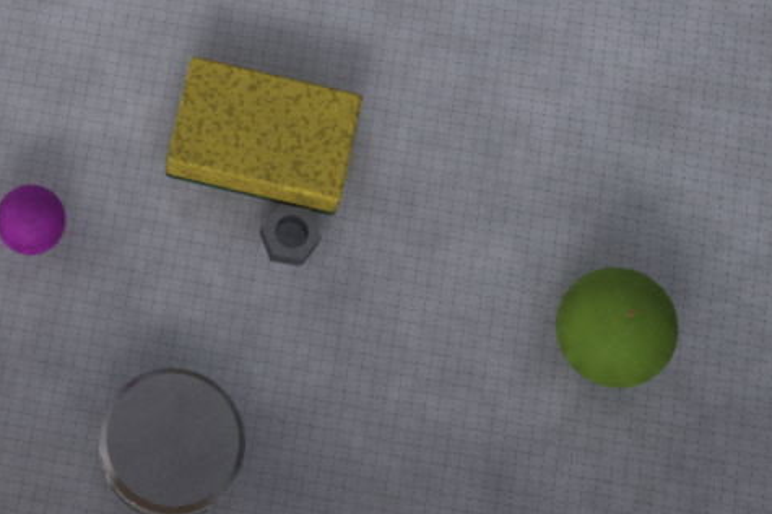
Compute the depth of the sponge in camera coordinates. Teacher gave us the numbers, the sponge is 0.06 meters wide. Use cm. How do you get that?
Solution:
Actual size: about 6.0 cm (given)
Endpoints: (249, 196), (277, 76)
Size in pixels = sqrt((277 - 249)^2 + (196 - 76)^2) = 123 px
Focal length: about 2230 px
Depth = focal length * actual size / size in pixels = 2230 * 6.0 / 123 = 108.8 cm
